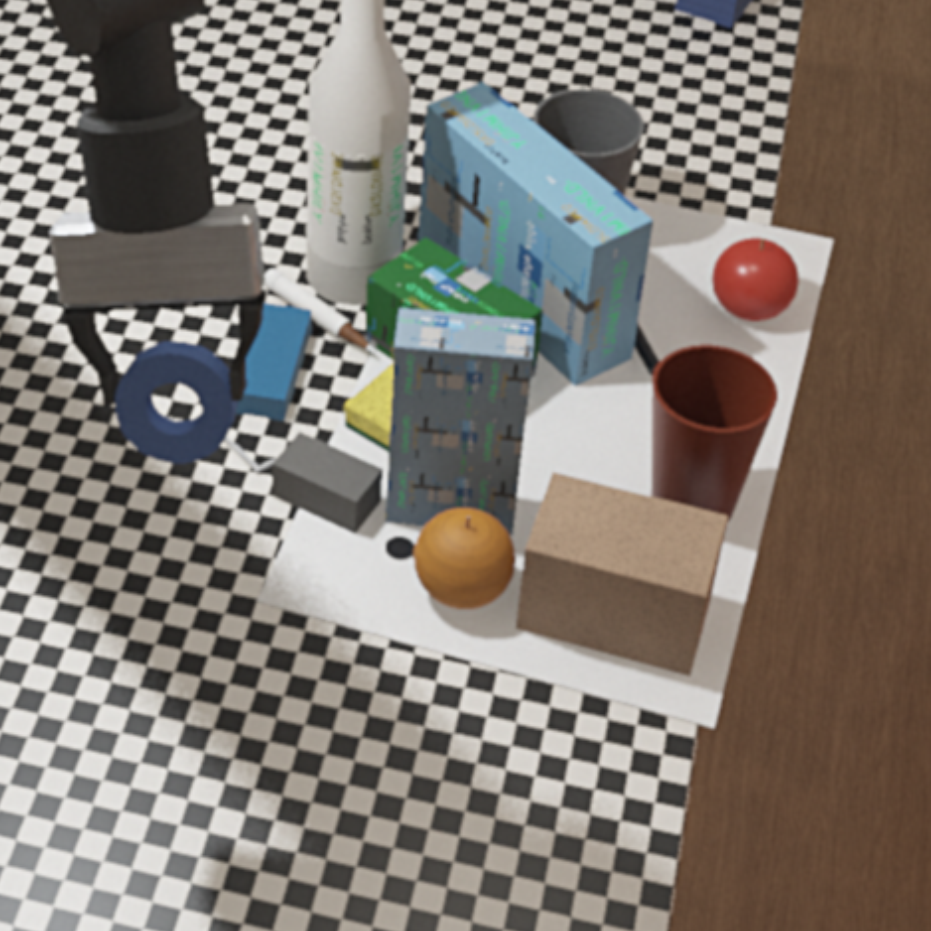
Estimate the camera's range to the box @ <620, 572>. Approximately 138 centimeters.
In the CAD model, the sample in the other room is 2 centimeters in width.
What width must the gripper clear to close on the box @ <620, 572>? Approximately 12 centimeters.
